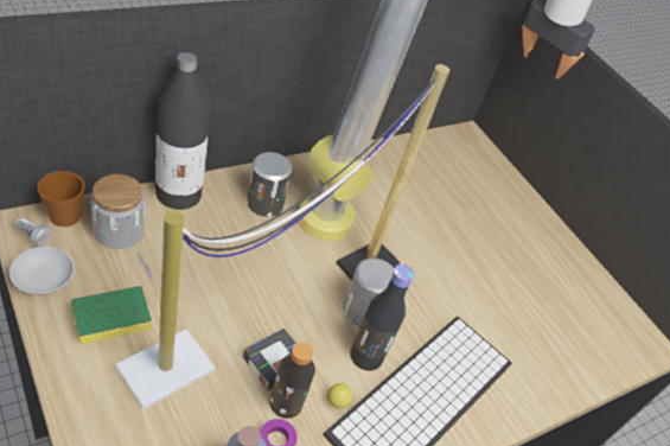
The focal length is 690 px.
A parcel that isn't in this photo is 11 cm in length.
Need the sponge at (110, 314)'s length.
~11.2 cm
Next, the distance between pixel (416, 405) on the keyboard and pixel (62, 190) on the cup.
~72.5 cm
